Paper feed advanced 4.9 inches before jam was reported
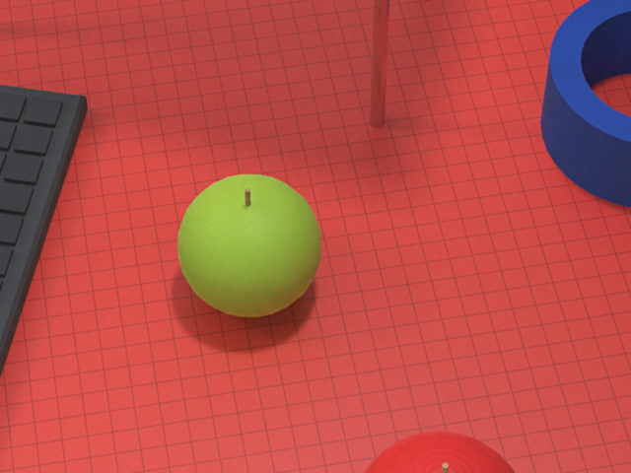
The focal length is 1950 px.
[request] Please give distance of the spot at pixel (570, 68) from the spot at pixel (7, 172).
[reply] 11.1 inches.
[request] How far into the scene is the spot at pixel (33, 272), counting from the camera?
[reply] 36.8 inches.
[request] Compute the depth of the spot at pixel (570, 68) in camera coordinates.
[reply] 37.7 inches.
